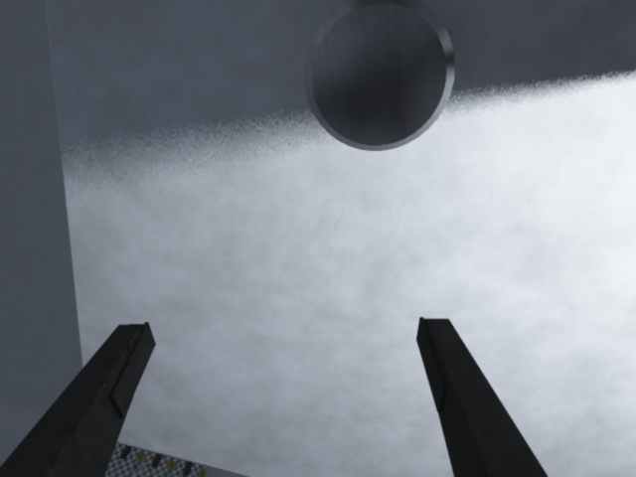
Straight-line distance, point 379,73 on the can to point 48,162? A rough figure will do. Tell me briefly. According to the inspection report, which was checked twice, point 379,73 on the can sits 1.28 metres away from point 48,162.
I'll go with the given 1.28 metres.
